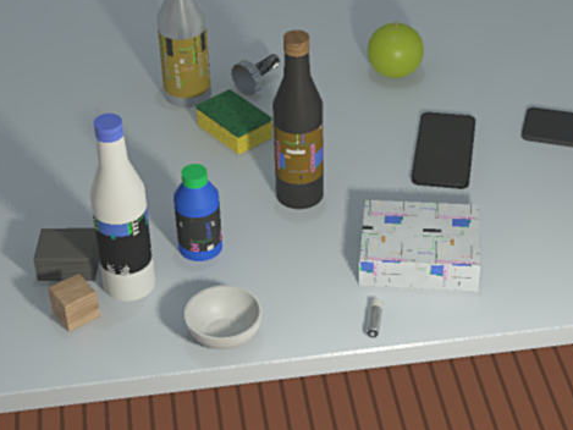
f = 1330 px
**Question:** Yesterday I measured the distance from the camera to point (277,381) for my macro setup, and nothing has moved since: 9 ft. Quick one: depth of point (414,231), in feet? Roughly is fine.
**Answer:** 6

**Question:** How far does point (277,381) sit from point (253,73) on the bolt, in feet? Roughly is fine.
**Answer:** 3

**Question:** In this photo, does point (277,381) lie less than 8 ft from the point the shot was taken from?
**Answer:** No.

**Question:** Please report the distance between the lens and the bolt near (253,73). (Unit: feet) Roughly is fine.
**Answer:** 7

